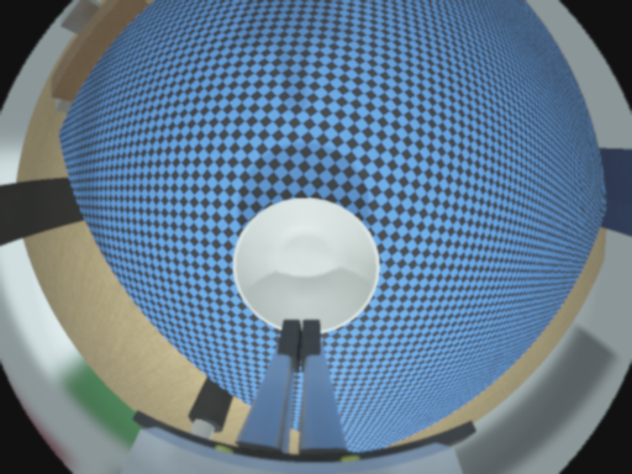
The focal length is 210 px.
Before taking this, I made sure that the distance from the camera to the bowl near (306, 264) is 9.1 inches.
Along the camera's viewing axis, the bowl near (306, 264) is 9.1 inches out.
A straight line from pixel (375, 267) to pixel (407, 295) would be 3.8 inches long.
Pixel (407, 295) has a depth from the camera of 9.7 inches.
